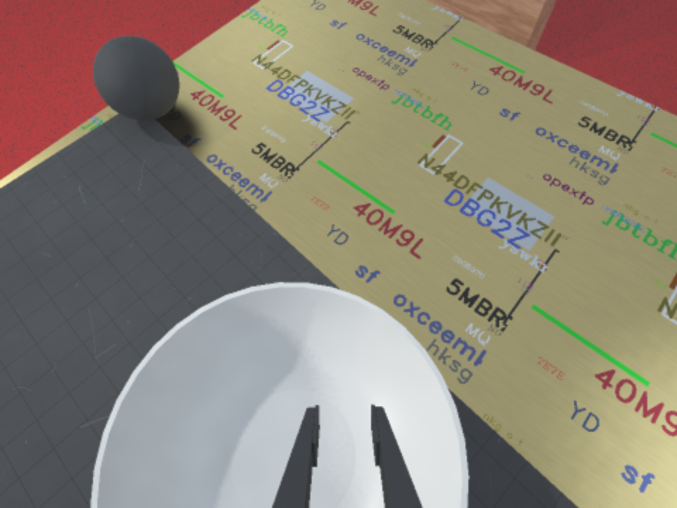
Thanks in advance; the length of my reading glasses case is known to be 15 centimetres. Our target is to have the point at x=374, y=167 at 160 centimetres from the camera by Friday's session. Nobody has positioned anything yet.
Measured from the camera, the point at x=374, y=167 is 34.6 centimetres away.
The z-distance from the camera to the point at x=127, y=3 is 180.7 centimetres.
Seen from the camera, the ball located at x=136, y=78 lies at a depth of 32.5 centimetres.
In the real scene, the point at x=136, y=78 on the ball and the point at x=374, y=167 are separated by 20.1 centimetres, point to point.
